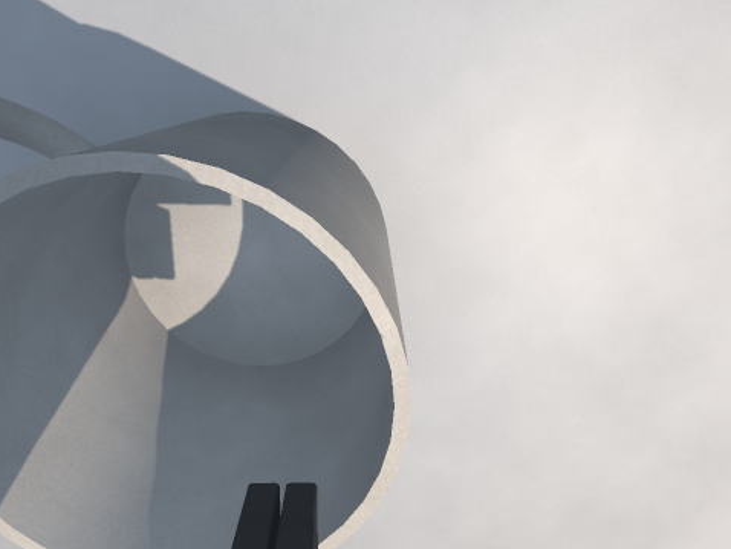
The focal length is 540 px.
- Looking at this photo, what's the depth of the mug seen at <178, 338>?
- Around 7.4 inches.
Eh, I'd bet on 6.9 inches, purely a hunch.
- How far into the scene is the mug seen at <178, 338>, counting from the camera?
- Around 7.4 inches.
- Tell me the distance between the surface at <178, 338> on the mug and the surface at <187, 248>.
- Around 1.3 inches.
